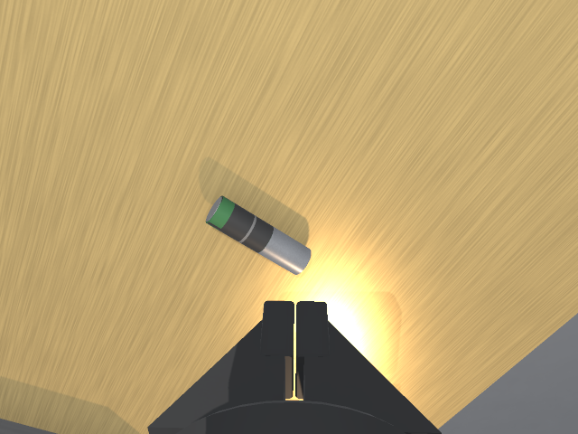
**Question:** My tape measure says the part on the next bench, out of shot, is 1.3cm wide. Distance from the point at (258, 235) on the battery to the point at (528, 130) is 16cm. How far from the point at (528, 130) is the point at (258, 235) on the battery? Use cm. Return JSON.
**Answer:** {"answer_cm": 16}

